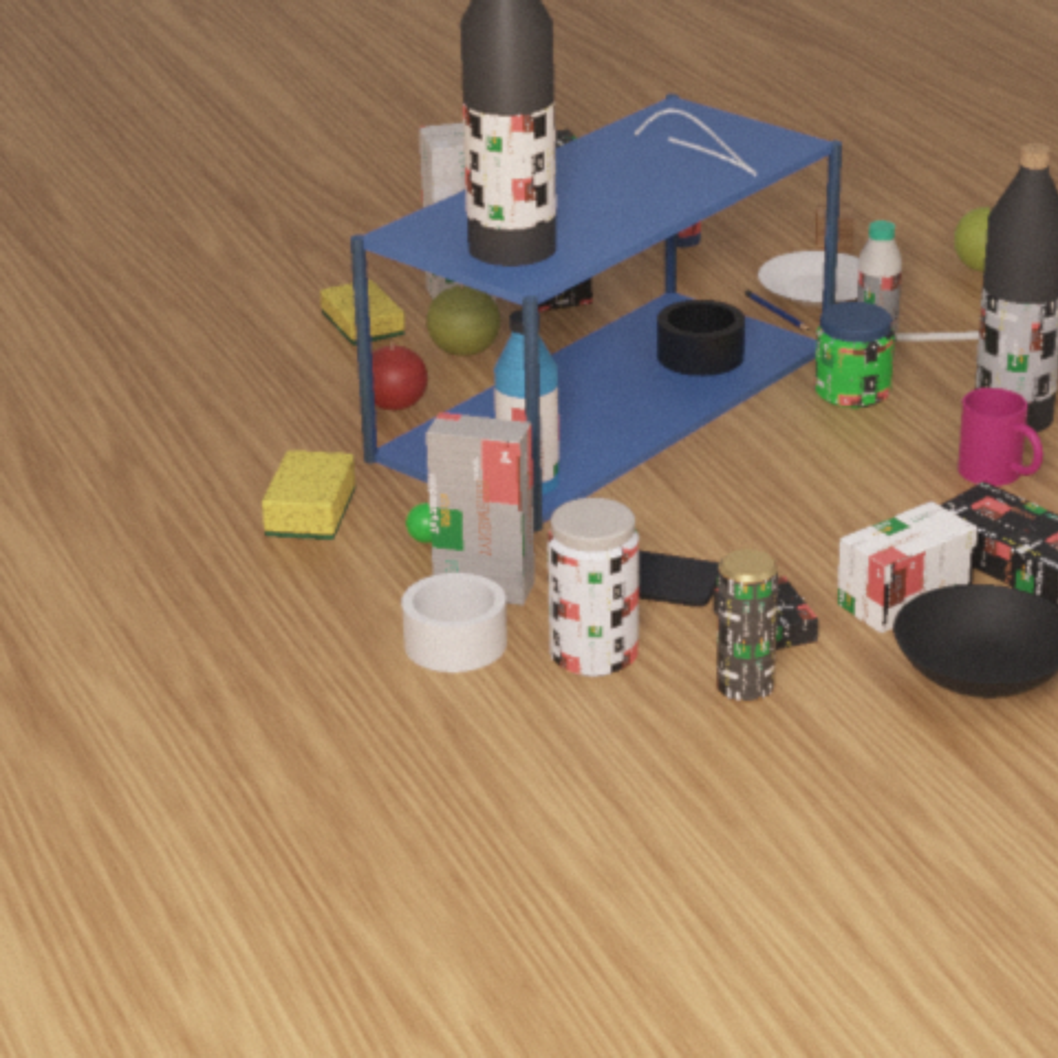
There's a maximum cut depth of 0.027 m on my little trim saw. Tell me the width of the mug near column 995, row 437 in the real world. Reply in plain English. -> That'd be about 0.08 m.
